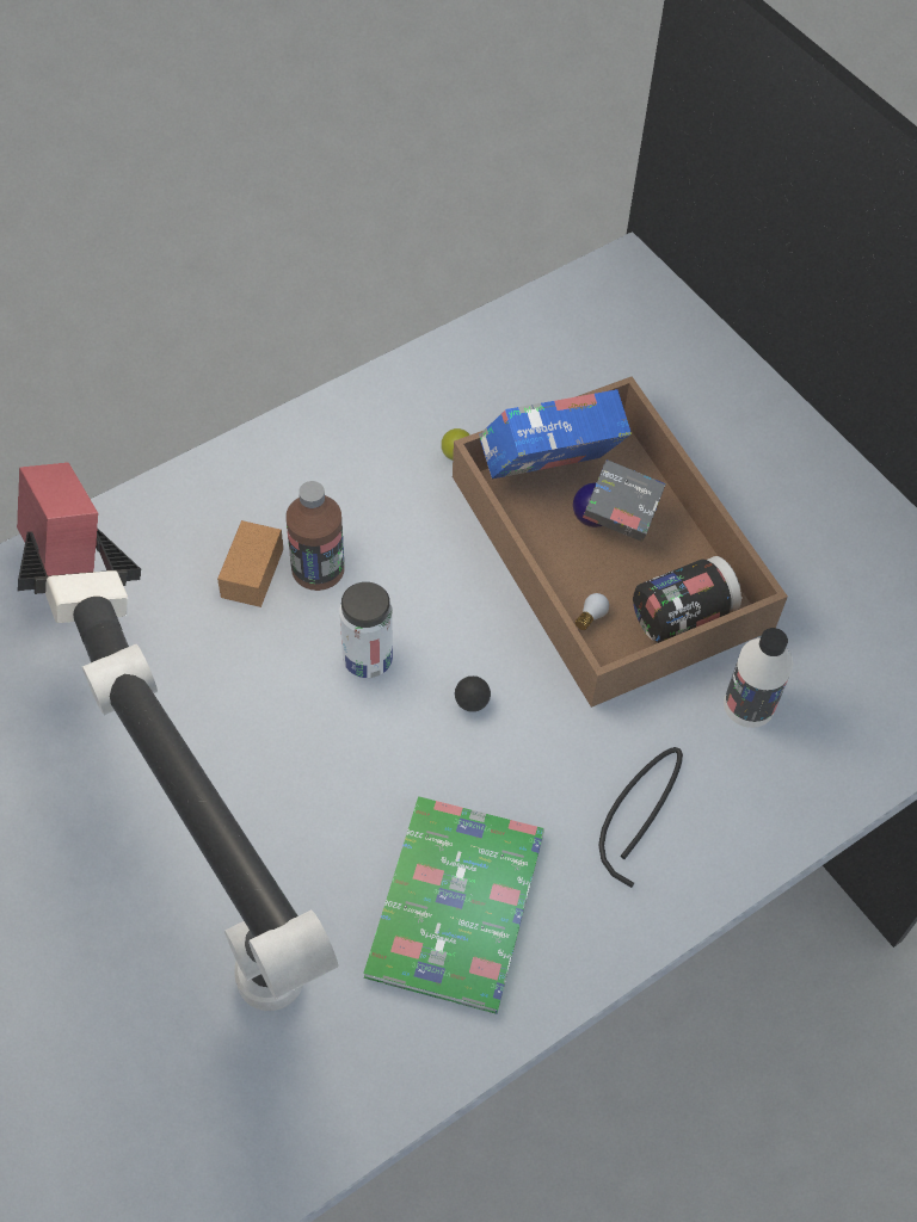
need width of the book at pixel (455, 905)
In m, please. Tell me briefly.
0.15 metres, roughly.

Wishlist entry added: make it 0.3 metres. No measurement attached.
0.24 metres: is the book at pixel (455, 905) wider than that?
no

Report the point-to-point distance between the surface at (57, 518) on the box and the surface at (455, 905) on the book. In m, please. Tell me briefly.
Estimated: 0.62 metres.

